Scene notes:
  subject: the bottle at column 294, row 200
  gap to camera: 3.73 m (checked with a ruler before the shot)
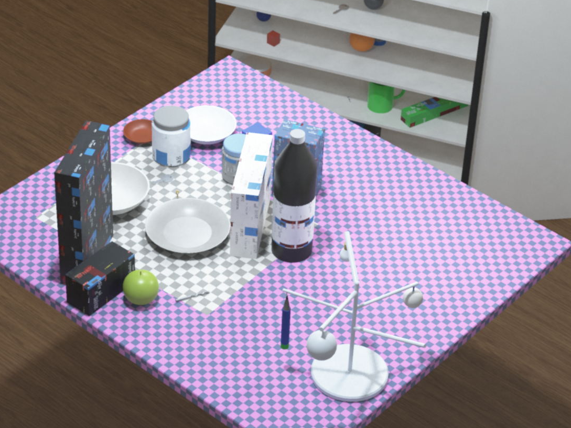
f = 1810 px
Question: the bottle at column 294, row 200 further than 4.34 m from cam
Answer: No

